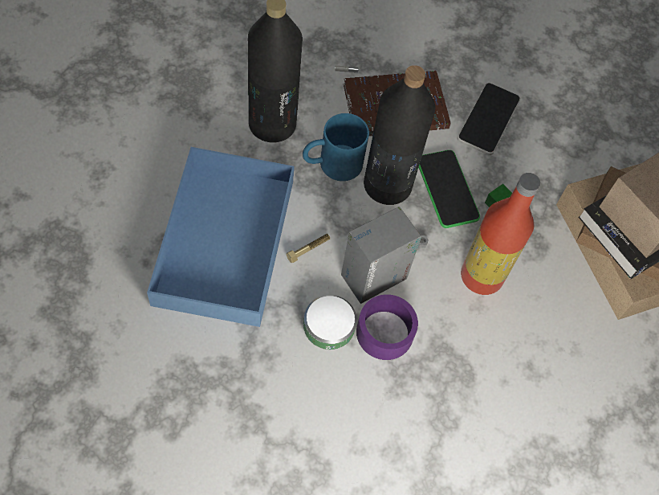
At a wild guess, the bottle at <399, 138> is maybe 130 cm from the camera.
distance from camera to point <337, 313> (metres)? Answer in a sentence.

It's 1.46 m away.

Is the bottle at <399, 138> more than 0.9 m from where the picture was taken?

Yep.

